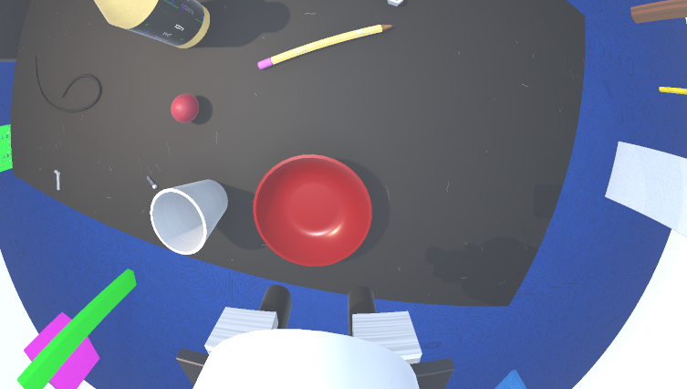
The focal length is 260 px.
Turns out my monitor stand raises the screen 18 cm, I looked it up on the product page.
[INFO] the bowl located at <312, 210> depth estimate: 27.6 cm.
